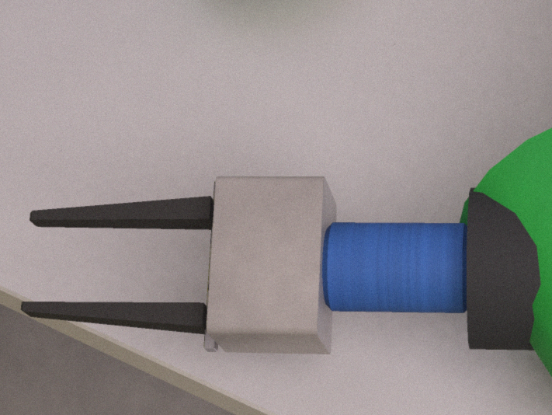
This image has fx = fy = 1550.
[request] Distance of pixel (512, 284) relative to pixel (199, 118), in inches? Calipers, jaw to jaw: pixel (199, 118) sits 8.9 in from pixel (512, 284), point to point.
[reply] 8.9
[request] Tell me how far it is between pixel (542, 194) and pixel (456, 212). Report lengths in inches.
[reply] 4.6
